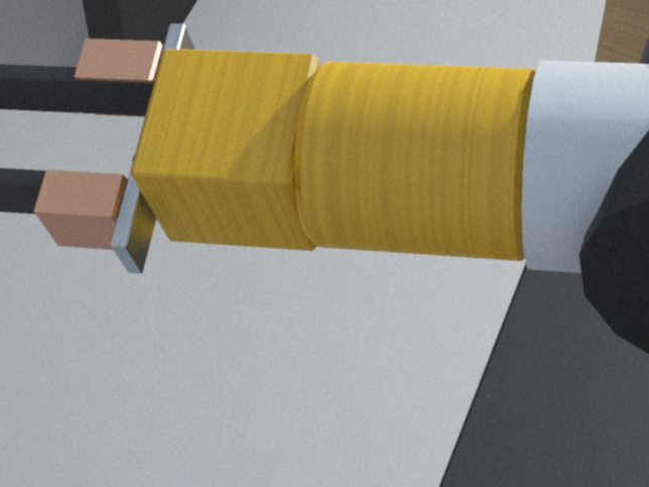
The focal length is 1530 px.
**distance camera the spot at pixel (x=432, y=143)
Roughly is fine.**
49 cm.

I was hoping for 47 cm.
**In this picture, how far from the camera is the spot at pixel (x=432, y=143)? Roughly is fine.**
49 cm.

